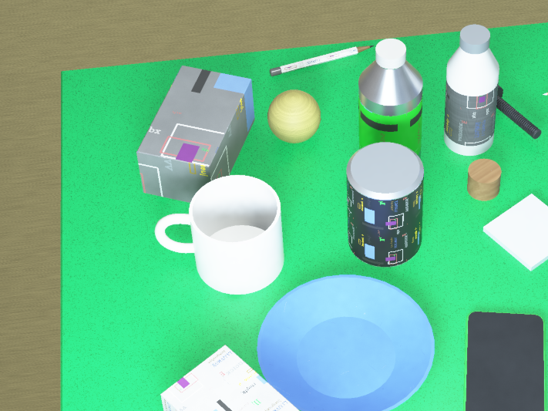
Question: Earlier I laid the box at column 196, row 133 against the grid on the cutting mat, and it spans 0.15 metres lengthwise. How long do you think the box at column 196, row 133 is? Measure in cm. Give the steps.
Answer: Physical size ≈ 15.0 cm (from the question)
Answer: 15.0 cm
